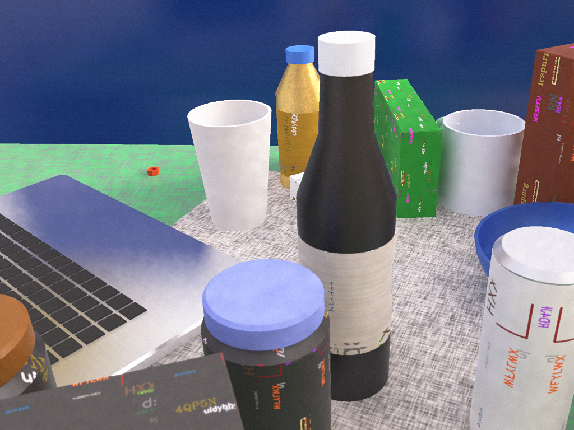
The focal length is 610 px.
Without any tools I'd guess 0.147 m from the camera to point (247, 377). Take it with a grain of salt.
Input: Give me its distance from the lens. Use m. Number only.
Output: 0.287
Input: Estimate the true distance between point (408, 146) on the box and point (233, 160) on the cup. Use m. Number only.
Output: 0.167
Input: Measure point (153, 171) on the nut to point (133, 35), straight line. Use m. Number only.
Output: 0.312
